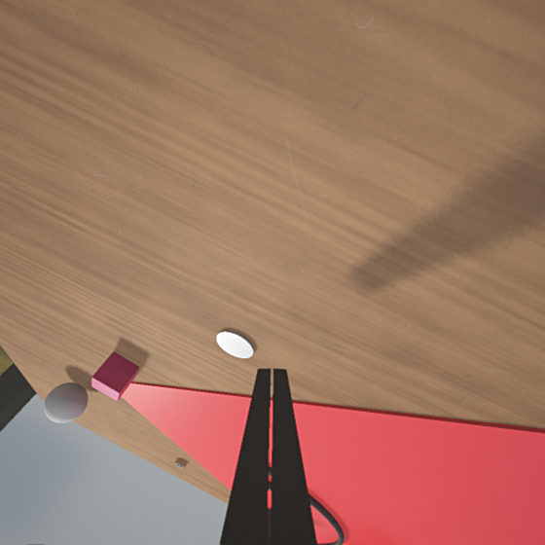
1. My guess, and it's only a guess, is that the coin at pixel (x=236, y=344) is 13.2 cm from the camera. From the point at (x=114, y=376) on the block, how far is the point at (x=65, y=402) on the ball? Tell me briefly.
Roughly 13.8 cm.
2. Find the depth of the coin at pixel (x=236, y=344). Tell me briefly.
17.1 cm or so.
